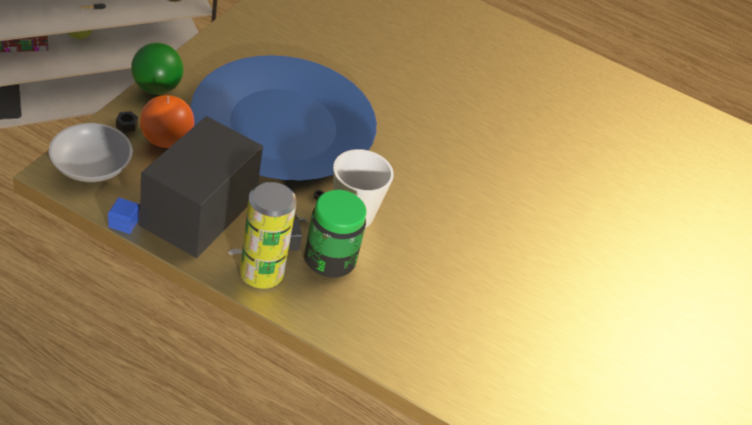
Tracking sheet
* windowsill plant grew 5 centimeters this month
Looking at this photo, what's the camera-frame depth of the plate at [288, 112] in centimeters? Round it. 146 centimeters
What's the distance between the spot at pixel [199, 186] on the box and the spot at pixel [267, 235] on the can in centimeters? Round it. 11 centimeters
